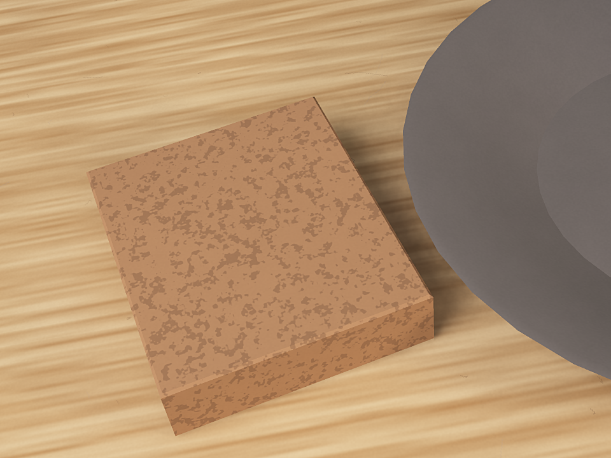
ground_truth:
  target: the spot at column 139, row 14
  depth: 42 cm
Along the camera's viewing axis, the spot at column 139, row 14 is 42 cm out.
